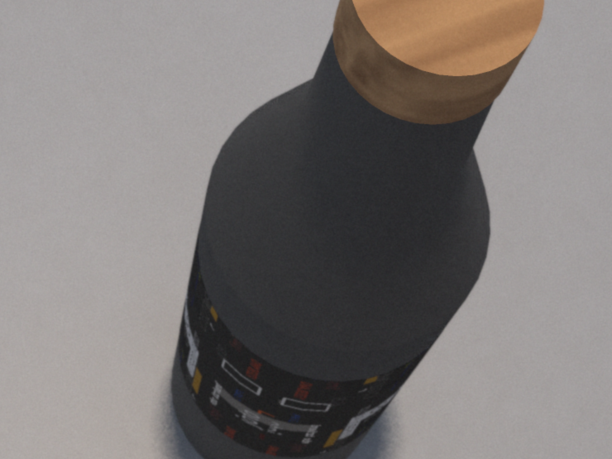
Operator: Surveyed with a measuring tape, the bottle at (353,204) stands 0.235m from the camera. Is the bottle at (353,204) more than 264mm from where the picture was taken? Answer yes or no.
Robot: no
